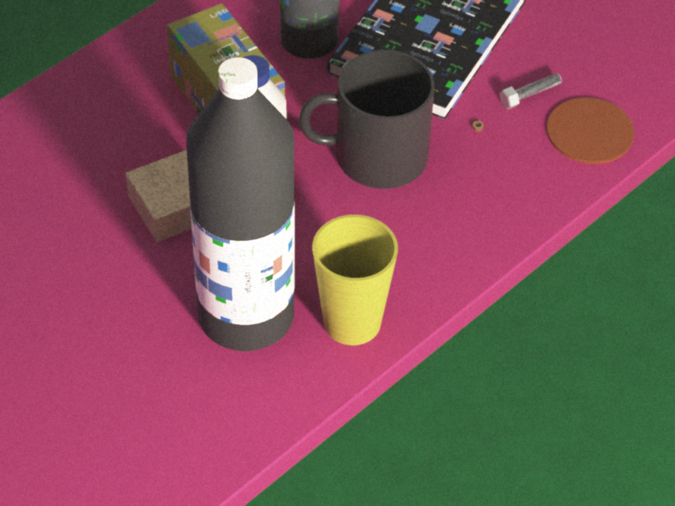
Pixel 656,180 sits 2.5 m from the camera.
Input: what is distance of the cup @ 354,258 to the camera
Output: about 1.45 m
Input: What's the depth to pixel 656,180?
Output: 2.5 m
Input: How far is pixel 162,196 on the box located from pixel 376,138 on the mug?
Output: about 0.18 m
